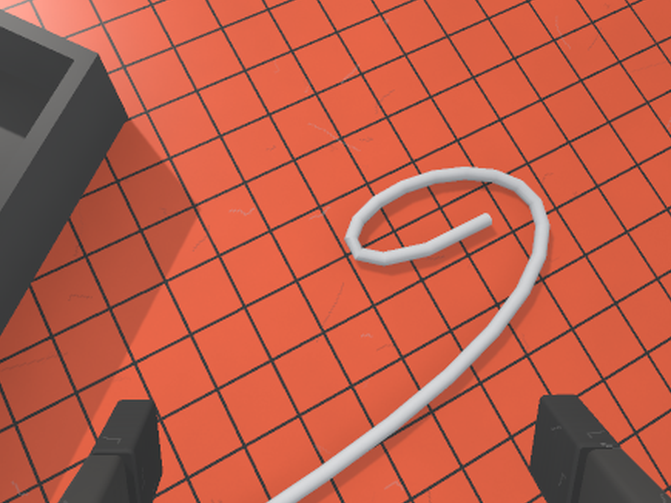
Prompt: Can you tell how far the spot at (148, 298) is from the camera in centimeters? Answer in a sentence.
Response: It's about 18 cm away.

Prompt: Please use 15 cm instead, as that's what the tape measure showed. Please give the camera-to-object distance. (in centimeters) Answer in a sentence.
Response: The camera is 15 cm from the spot at (148, 298).

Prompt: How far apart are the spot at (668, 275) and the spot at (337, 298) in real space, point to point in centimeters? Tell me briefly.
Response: Straight line: 11 cm.

